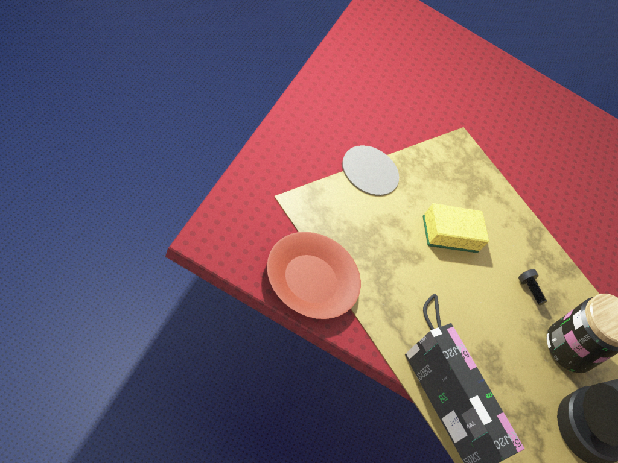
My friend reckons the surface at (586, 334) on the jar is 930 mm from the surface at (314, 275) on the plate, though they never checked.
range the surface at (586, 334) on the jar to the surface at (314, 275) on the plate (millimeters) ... 402
